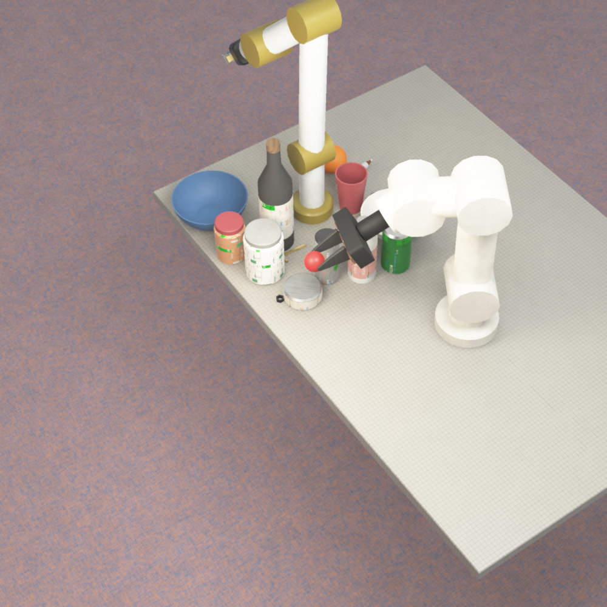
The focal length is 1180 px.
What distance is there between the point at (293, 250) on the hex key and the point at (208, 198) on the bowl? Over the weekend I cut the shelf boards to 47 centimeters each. About 26 centimeters.
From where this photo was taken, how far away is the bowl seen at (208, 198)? 278 centimeters.
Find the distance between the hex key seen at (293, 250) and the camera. Maybe 267 centimeters.
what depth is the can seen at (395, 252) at 257 centimeters.
